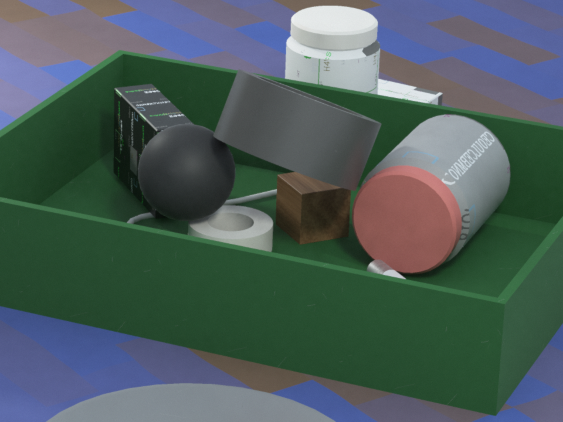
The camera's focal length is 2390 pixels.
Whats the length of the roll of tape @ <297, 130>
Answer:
10 centimeters.
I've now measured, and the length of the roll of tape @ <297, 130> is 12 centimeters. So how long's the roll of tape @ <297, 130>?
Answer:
12 centimeters.
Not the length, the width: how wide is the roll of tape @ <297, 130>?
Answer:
6 centimeters.
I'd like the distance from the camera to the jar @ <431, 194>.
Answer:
188 centimeters.
